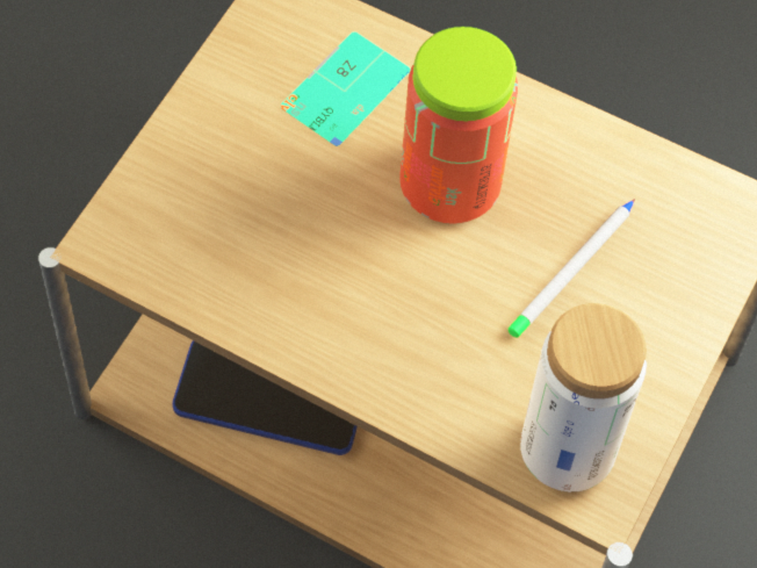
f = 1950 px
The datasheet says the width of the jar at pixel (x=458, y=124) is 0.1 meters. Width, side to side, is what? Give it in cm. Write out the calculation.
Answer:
Real size ≈ 10.0 cm (your figure)
So the width is 10.0 cm.
